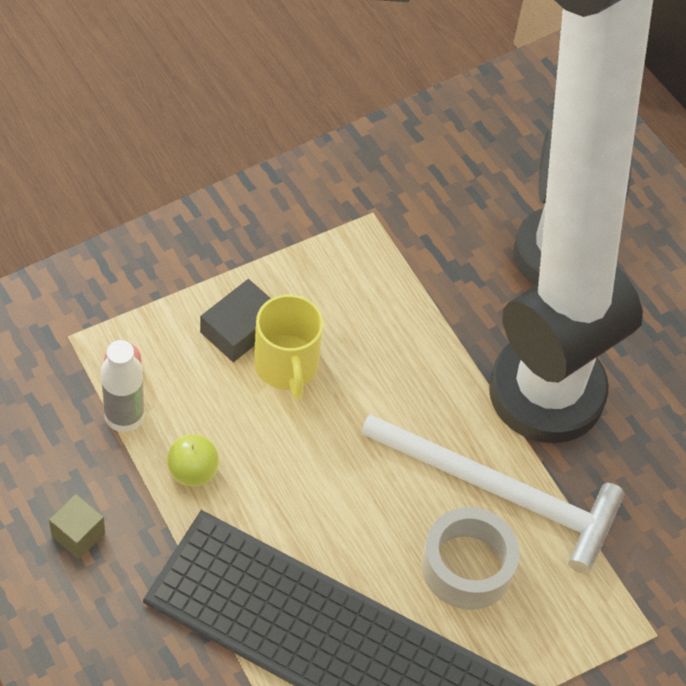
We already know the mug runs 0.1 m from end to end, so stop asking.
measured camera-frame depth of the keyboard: 1.7 m
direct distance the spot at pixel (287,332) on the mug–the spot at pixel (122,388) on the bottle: 0.2 m
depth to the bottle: 1.7 m
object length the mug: 0.1 m
